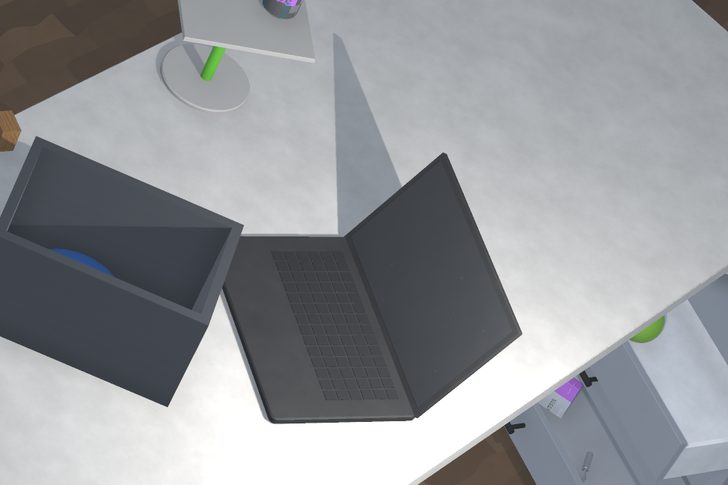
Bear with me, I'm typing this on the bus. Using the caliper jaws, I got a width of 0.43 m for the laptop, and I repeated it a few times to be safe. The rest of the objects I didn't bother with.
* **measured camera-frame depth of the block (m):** 5.22
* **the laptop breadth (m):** 0.43
